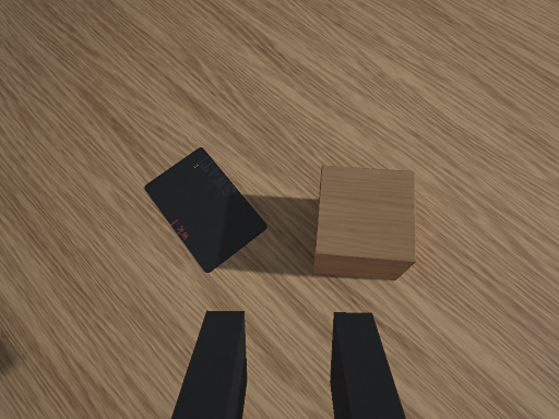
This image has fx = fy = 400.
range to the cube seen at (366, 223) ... 8.7 inches
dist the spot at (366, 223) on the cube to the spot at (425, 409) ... 4.6 inches
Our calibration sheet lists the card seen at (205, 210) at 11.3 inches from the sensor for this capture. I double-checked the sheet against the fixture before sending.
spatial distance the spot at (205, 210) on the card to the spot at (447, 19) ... 10.2 inches
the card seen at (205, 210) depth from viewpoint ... 11.3 inches
